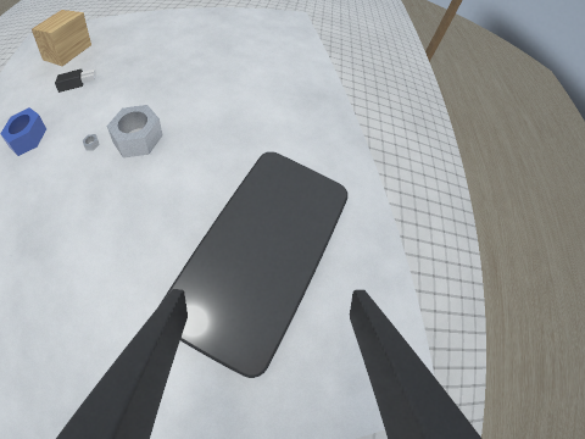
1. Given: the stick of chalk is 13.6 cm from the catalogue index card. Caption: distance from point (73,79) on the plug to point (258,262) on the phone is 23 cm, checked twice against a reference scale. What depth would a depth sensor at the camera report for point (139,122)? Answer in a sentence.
The depth is 20 cm.
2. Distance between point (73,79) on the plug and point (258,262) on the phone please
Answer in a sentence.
I'll go with the given 23 cm.
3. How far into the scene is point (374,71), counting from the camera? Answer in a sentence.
The camera is 29.9 cm from point (374,71).
